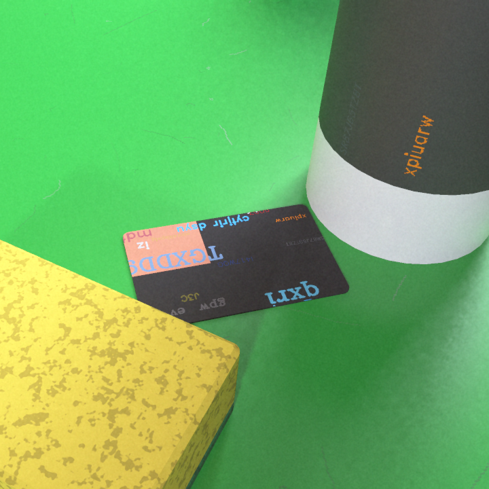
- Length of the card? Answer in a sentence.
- The overall length of the card works out to 8.6 cm.
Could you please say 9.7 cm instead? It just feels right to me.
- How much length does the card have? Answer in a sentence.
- The overall length of the card works out to 8.6 cm.
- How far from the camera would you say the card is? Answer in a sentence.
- The card has a depth from the camera of 27.4 cm.
